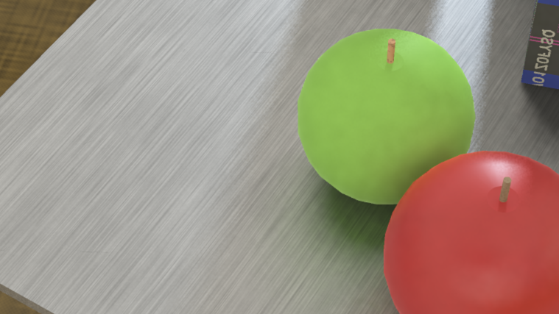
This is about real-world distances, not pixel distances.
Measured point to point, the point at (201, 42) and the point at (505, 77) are 12.8 centimeters apart.
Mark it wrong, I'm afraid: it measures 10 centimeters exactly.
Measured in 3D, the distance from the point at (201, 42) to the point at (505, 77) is 10 centimeters.
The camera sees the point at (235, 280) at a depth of 35.8 centimeters.
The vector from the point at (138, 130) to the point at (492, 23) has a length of 12.4 centimeters.
